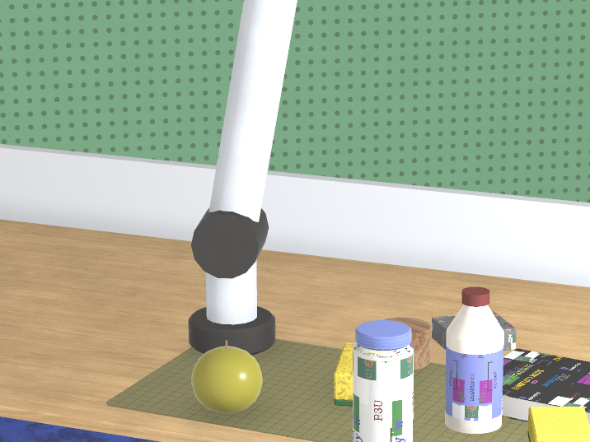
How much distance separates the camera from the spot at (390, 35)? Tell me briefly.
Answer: Roughly 15.7ft from the viewpoint.
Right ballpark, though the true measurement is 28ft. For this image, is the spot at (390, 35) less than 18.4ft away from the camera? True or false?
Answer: False.
